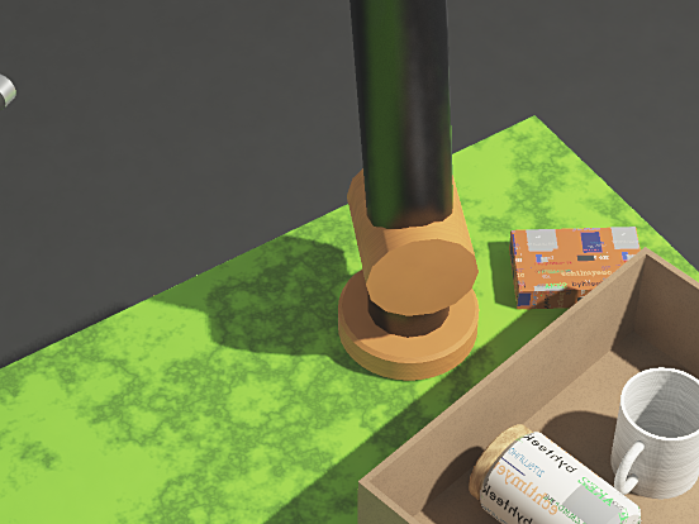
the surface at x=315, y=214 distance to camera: 3.2 m.
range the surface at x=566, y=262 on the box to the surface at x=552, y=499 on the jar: 0.3 m.
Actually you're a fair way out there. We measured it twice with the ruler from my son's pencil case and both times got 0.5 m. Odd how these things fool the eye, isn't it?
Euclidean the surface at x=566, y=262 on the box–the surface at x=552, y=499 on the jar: 0.5 m.
